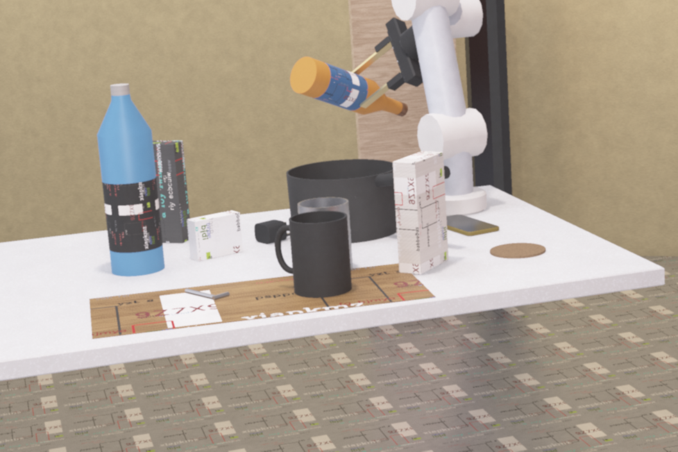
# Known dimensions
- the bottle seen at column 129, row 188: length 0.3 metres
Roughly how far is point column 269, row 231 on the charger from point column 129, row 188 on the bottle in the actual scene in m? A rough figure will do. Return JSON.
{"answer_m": 0.3}
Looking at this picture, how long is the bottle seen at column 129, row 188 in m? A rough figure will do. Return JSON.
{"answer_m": 0.3}
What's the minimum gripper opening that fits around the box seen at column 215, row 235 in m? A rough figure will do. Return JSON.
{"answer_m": 0.1}
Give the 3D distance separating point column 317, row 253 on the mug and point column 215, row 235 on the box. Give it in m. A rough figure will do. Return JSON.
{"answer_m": 0.3}
